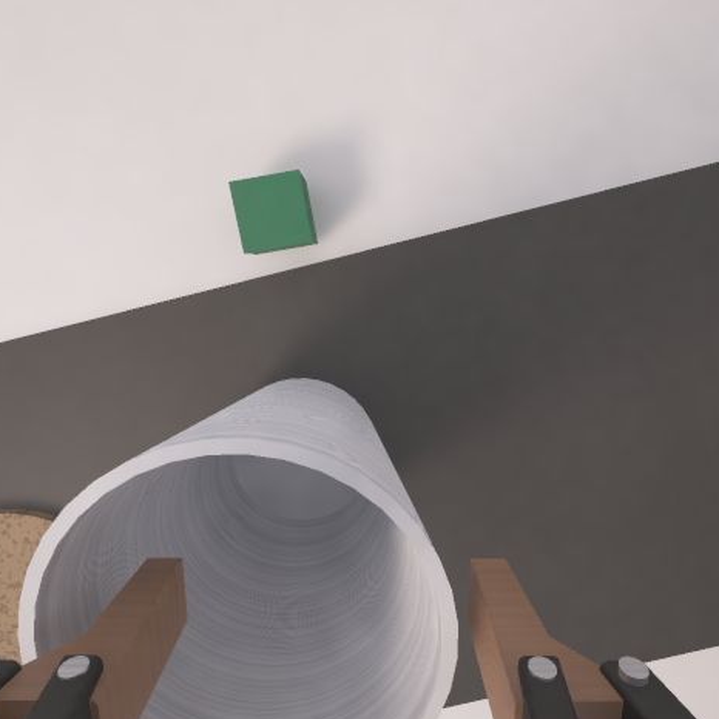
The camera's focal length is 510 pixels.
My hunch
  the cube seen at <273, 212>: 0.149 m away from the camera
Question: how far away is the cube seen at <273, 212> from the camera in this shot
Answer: 0.166 m.

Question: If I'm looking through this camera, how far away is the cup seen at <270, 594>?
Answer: 0.167 m.

